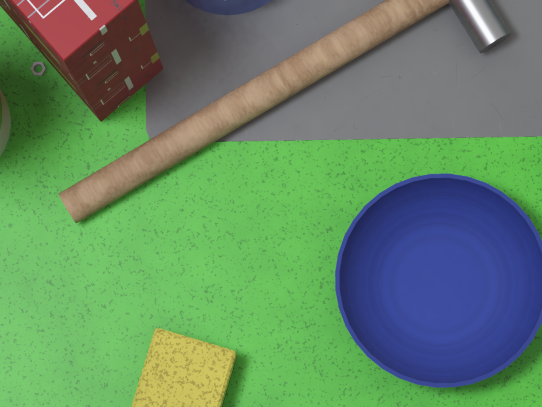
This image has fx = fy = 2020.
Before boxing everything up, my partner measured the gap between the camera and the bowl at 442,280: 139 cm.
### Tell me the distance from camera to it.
139 cm

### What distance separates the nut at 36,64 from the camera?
roughly 141 cm

